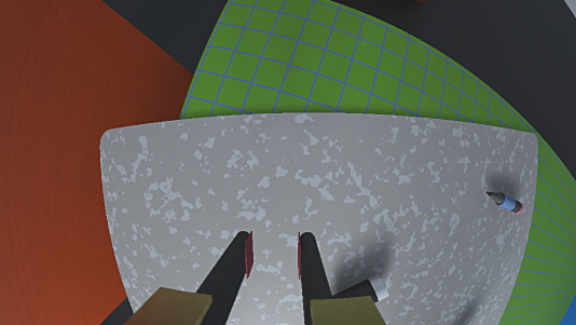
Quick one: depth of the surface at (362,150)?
Around 19.3 cm.
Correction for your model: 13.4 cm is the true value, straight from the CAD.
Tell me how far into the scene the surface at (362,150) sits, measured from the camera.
From what you told me, 13.4 cm.
